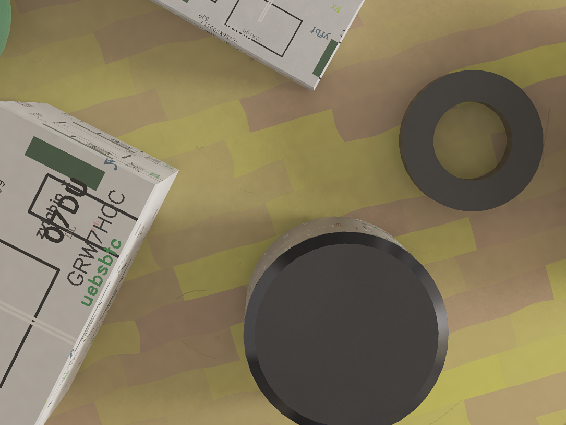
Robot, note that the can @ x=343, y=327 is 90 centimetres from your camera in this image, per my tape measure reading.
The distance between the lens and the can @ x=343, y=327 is 90 centimetres.
